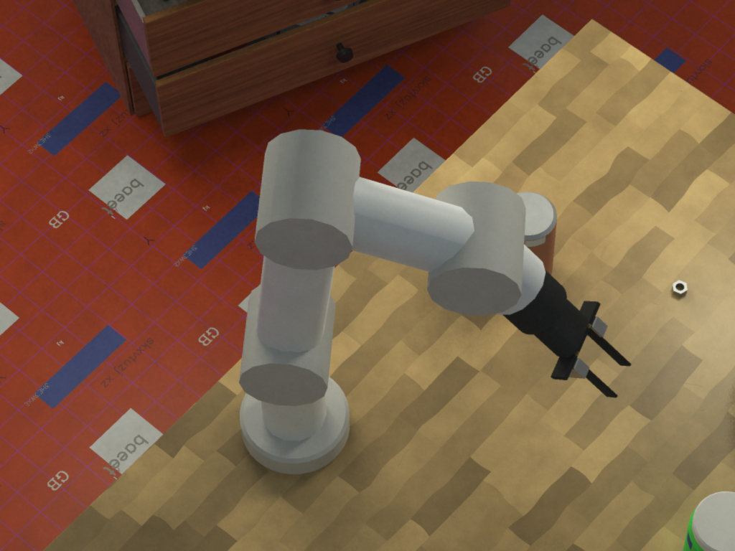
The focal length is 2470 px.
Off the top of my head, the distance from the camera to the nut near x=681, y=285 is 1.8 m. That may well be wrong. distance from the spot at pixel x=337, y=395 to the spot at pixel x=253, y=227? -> 1.2 m
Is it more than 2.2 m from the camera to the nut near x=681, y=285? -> yes
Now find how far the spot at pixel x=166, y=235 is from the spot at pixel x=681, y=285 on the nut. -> 1.3 m
